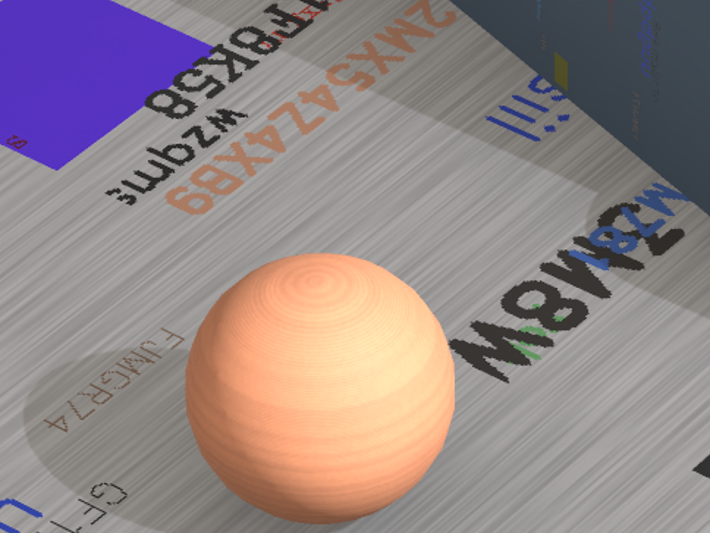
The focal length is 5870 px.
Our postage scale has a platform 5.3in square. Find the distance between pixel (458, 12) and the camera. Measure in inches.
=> Roughly 41.2in
